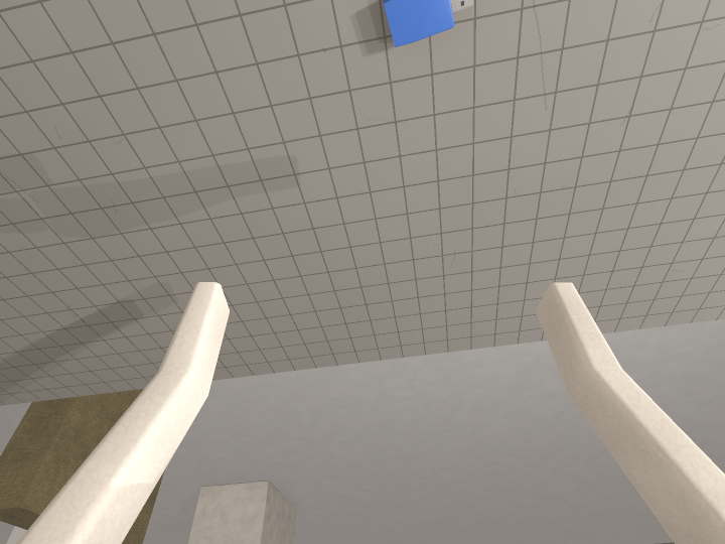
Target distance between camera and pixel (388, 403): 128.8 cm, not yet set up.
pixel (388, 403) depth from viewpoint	163 cm
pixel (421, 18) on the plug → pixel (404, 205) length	7.8 cm
